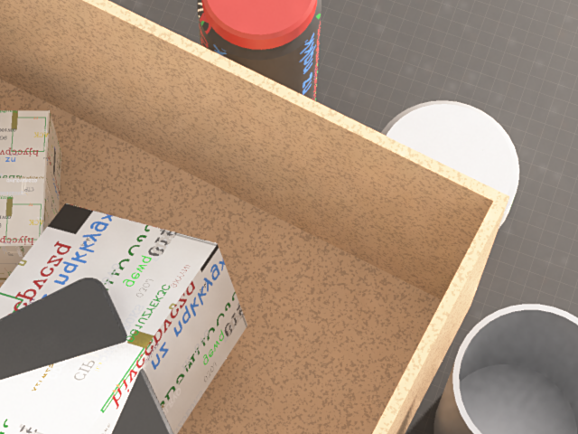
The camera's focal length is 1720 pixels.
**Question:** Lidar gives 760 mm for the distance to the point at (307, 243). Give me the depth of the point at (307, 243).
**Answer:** Based on your figure, 760 mm.

